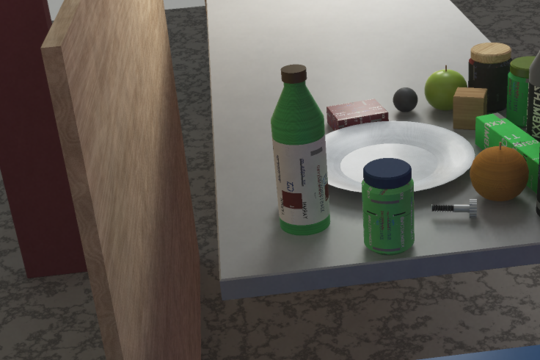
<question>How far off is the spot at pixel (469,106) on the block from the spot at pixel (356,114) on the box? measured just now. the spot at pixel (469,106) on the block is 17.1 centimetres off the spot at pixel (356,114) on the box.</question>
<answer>17.1 centimetres</answer>
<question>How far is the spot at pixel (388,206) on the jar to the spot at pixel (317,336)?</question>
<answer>about 149.1 centimetres</answer>
